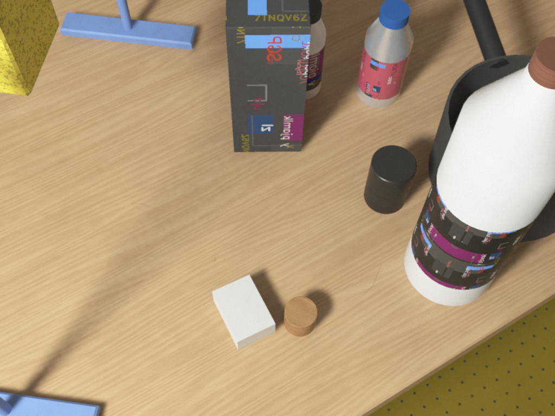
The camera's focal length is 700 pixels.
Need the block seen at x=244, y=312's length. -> The longest visible dimension of the block seen at x=244, y=312 is 6 centimeters.
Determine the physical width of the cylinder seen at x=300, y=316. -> The span of the cylinder seen at x=300, y=316 from edge to edge is 3 centimeters.
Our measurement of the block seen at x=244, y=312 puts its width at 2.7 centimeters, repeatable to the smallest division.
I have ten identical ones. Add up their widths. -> Going by the figure you gave, it's 27 centimeters.
